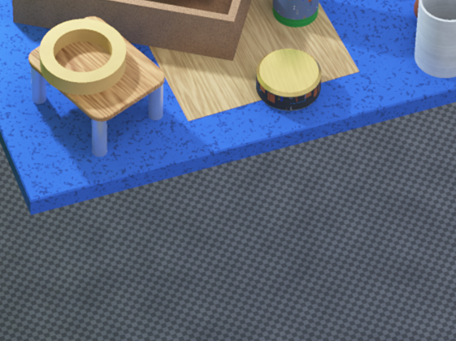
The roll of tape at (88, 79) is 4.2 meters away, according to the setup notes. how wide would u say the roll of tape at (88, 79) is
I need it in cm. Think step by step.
Distance = 420.0 cm (your figure)
Edges: (40, 57), (125, 57)
Size in the image = 125 - 40 = 85 px
Focal length ≈ 3270 px
Actual size = distance * size in the image / focal length = 420.0 * 85 / 3270 = 10.9 cm
